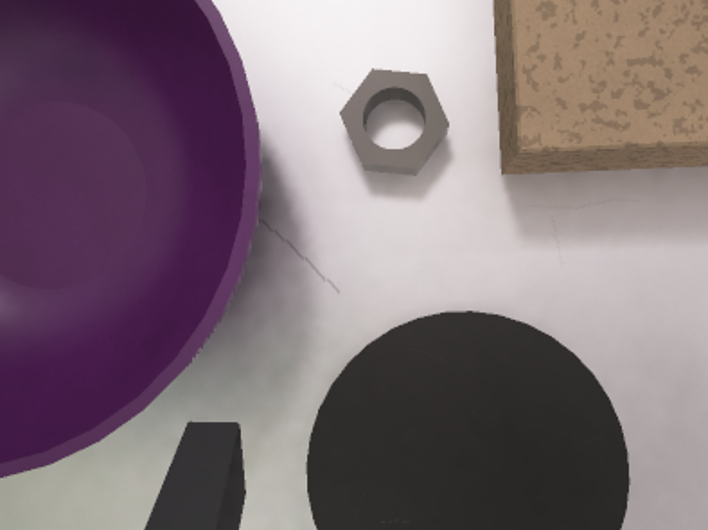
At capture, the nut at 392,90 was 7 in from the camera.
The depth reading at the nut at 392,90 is 7 in.
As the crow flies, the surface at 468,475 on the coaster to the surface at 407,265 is 2 in.
